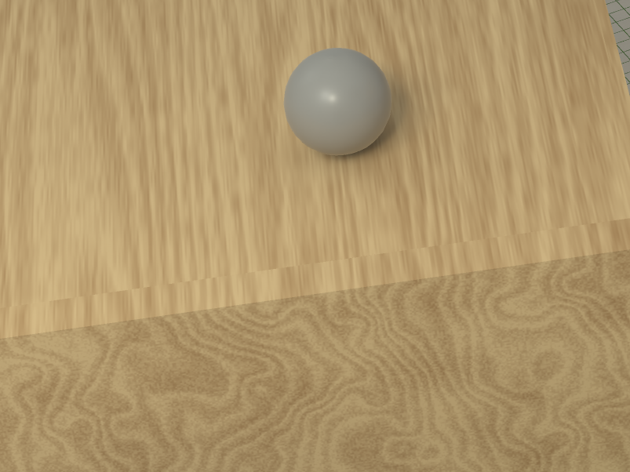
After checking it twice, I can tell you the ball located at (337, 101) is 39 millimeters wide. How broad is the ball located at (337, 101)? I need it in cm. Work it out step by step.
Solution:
True size: about 3.9 cm (as stated)
So the width is 3.9 cm.
